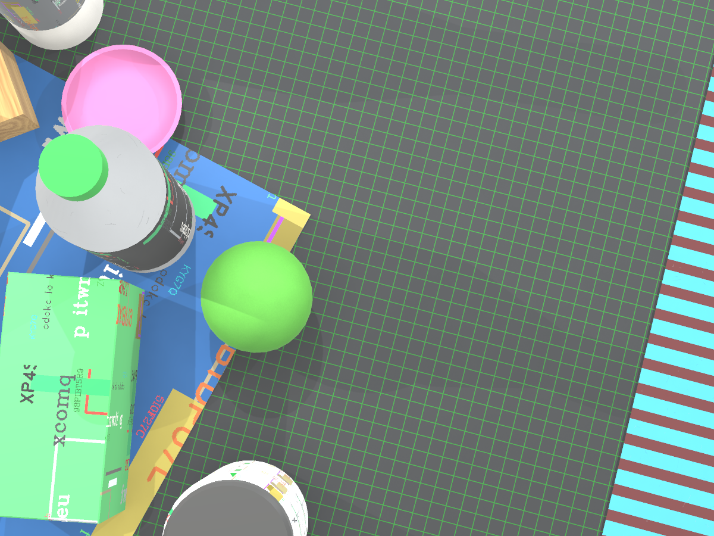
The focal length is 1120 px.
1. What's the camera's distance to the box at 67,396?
It's about 627 mm away.
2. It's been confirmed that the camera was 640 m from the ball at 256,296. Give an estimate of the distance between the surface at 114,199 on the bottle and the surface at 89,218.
Roughly 16 mm in a straight line.
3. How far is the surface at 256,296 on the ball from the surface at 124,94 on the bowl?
Close to 174 mm.
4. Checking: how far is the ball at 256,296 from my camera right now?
I think there's been a mix-up: it looks like 638 mm, not 640 m.
